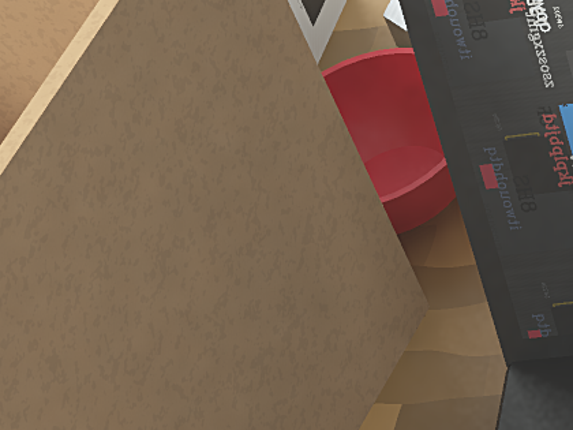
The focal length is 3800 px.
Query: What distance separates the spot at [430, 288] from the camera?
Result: 1.38 m.
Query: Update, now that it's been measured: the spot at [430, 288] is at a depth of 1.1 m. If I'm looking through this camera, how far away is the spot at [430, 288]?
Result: 1.1 m.
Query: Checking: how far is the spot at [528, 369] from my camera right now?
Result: 1.05 m.
